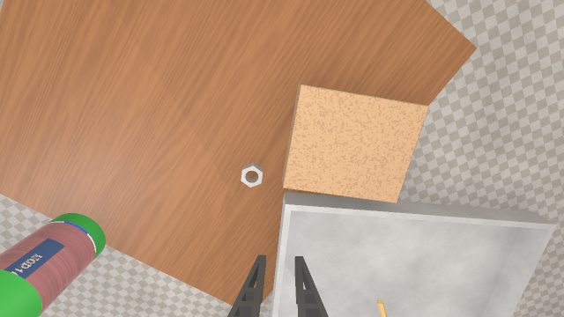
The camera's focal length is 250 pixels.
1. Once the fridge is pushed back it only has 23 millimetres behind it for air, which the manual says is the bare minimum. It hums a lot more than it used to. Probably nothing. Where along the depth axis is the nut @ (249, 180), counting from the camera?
The scene depth at the nut @ (249, 180) is 244 millimetres.
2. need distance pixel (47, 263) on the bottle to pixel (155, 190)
The 3D distance between pixel (47, 263) on the bottle and pixel (155, 190) comes to 95 millimetres.
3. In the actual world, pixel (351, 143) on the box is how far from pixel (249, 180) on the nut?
Measured point to point, pixel (351, 143) on the box and pixel (249, 180) on the nut are 99 millimetres apart.
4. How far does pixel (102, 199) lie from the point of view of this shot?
The camera is separated from pixel (102, 199) by 252 millimetres.
